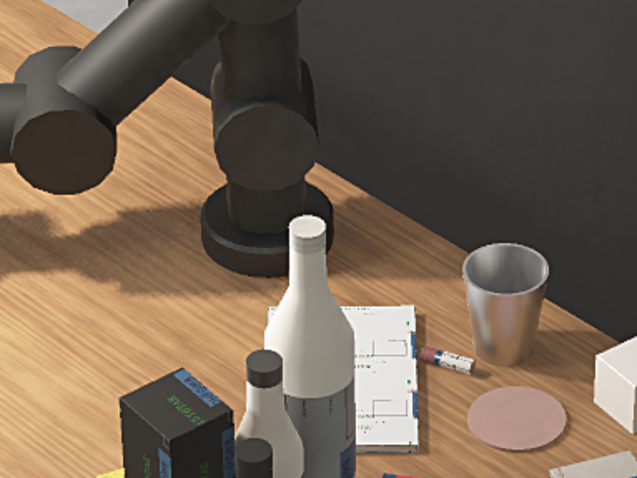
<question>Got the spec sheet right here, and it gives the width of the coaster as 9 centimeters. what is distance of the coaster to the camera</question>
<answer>~330 centimeters</answer>
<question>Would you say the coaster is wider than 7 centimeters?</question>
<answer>yep</answer>
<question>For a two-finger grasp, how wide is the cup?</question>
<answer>~7 centimeters</answer>
